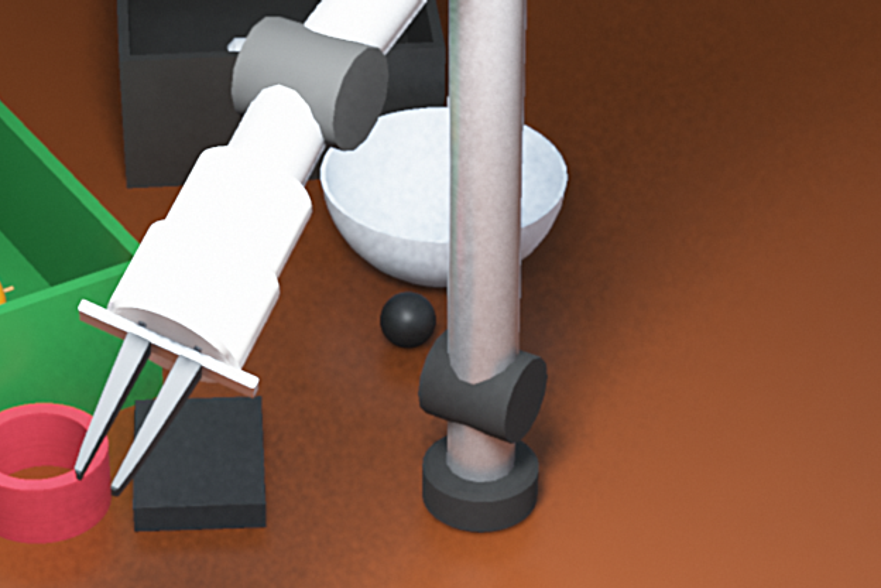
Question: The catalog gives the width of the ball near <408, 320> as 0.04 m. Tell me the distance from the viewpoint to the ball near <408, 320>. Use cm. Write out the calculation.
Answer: Physical span ≈ 4.0 cm (as stated)
Opposite edges: (380, 320), (435, 320)
Span in pixels = 435 - 380 = 55 px
Focal length ≈ 2950 px
Depth = focal length · physical span / span in pixels = 2950 · 4.0 / 55 = 214.5 cm
